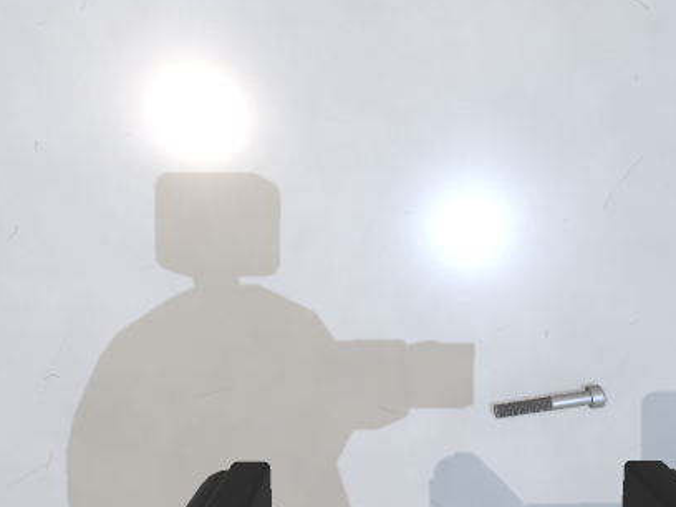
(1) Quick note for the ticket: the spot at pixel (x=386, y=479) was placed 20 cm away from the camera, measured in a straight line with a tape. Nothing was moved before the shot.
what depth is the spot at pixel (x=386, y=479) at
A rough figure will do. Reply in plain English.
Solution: According to the information above, 20 cm.
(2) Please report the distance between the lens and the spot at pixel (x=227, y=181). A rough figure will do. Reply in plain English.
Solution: It's 20 cm away.
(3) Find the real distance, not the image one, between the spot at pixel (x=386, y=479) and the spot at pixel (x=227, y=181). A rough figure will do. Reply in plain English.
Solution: I get 12 cm.
